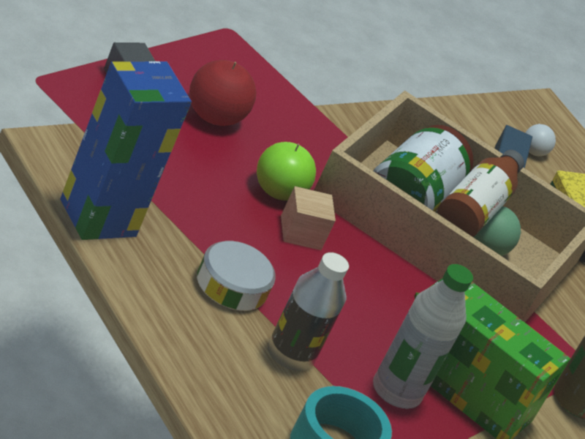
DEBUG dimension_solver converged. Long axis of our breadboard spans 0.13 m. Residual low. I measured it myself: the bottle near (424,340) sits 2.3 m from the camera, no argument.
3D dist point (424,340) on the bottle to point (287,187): 0.3 m
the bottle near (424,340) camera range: 2.3 m
